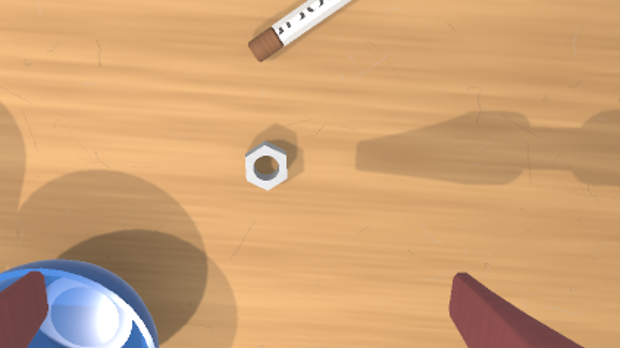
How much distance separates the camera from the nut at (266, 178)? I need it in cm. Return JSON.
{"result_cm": 20.9}

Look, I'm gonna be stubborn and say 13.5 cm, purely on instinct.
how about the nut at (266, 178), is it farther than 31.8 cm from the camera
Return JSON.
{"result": false}

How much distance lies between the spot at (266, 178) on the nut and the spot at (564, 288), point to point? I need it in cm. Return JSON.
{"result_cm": 16.9}

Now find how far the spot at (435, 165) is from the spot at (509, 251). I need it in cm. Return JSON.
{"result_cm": 6.2}

